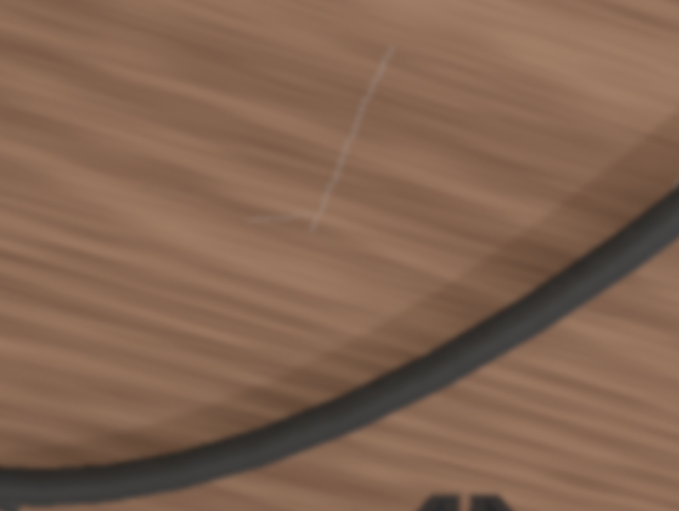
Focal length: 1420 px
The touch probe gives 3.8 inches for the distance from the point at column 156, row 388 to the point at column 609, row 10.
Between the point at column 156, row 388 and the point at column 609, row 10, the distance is 3.8 inches.
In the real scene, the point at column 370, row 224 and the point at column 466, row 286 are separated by 0.7 inches, point to point.
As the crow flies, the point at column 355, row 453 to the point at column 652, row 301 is 2.3 inches.
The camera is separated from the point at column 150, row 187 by 8.6 inches.
